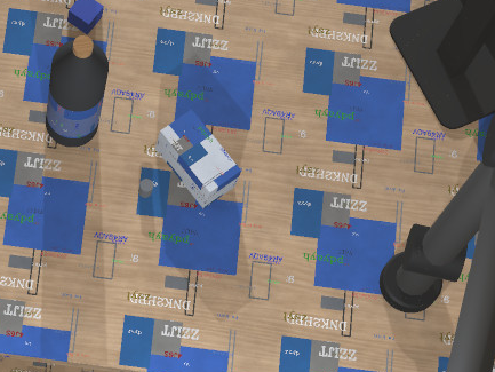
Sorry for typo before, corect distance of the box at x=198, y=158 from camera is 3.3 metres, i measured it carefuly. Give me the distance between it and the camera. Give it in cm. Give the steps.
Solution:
Depth ≈ 330.0 cm (from the question)
No estimate is needed, so the answer is 330.0 cm.
